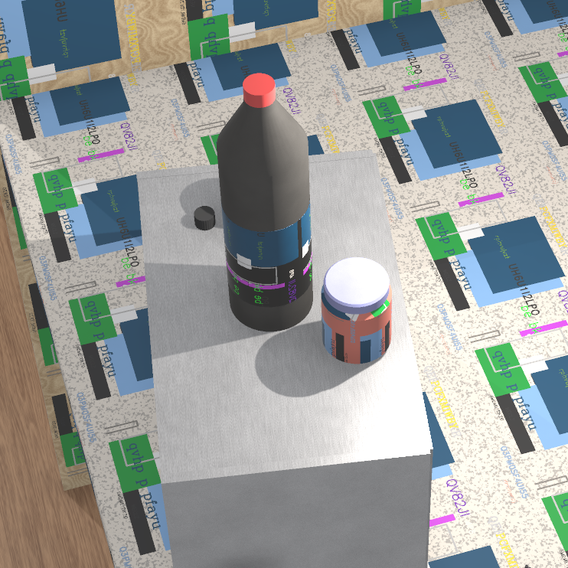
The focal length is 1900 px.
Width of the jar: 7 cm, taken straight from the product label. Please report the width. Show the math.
True size = 7.0 cm (as stated)
No estimate is needed, so the answer is 7.0 cm.
